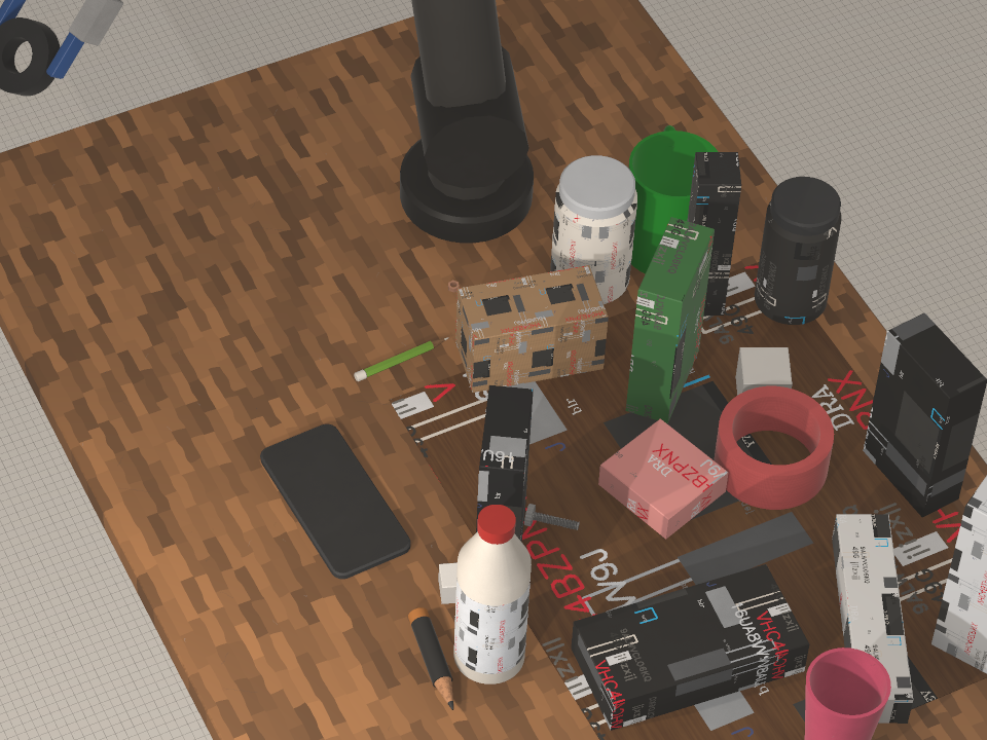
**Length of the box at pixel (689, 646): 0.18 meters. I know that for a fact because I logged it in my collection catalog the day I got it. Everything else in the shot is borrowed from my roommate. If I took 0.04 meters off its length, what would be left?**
That would be 0.14 meters.

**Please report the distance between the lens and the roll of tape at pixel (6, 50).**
2.75 meters from the camera.

